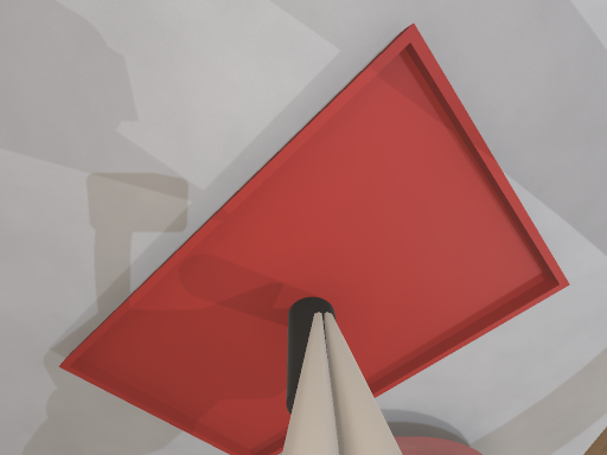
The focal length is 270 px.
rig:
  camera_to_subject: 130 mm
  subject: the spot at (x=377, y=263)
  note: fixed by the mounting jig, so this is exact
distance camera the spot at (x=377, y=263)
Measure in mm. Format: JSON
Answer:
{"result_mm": 130}
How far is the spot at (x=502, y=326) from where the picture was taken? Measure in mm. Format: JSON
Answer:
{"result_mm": 153}
